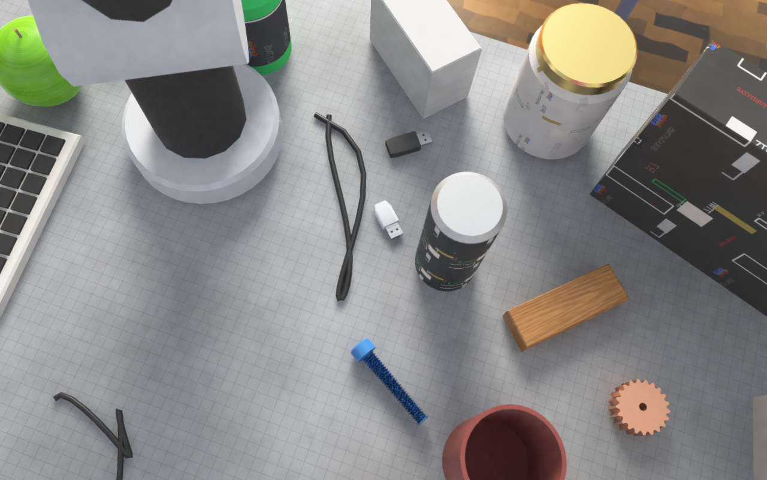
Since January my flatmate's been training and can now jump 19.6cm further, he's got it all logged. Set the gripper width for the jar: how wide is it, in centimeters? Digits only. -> 8
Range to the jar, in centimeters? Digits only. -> 50.6
